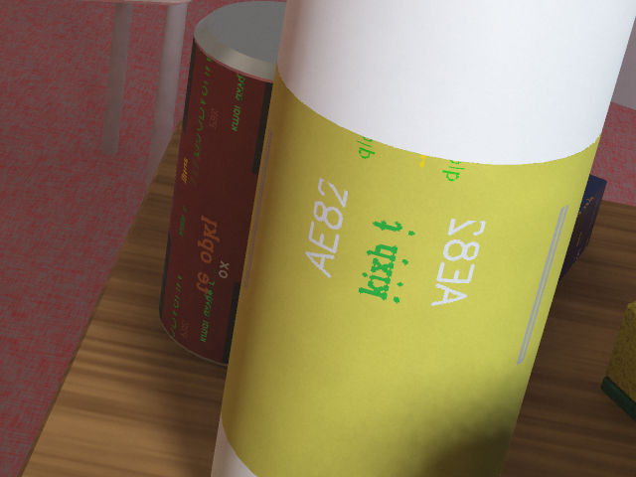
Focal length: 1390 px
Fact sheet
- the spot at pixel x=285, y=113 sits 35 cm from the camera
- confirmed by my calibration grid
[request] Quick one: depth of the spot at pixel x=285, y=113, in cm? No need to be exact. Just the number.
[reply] 35
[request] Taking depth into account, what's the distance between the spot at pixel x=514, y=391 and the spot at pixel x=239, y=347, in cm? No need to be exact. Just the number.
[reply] 8
